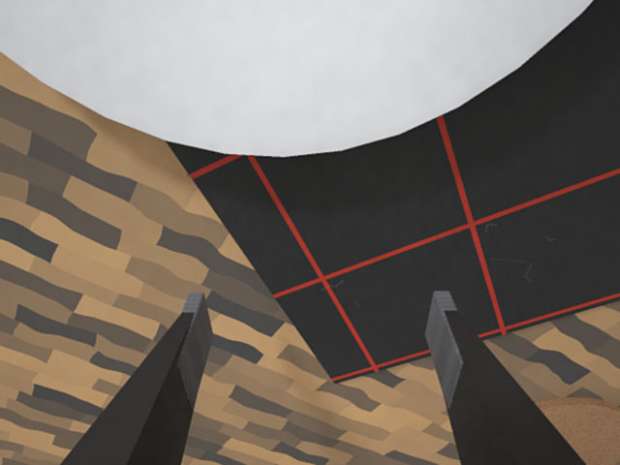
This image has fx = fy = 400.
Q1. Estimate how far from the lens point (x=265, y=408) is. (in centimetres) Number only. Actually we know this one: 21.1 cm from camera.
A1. 21.1

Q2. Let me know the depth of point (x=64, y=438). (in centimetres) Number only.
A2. 22.7

